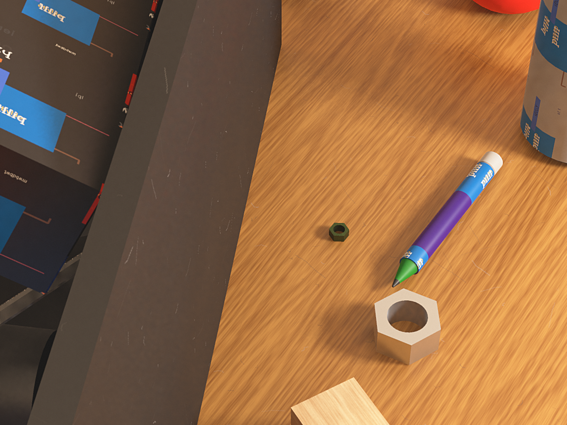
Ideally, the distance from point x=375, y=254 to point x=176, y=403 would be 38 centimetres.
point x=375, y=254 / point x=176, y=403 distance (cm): 19
